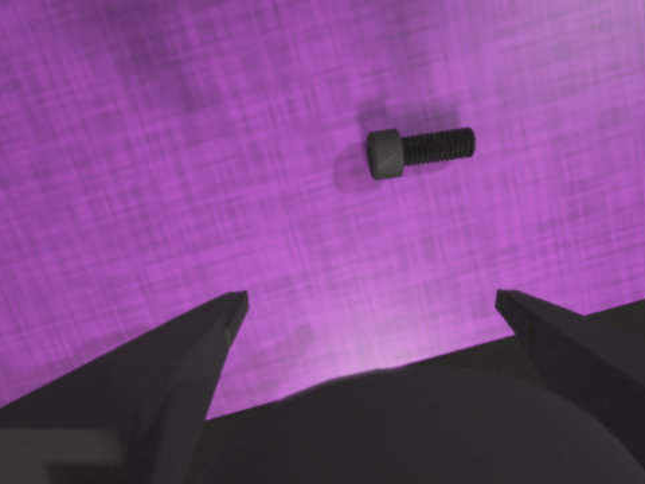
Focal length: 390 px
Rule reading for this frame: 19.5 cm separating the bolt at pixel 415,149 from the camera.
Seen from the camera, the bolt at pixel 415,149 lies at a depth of 19.5 cm.
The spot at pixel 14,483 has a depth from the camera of 6.7 cm.
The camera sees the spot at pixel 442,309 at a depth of 23 cm.
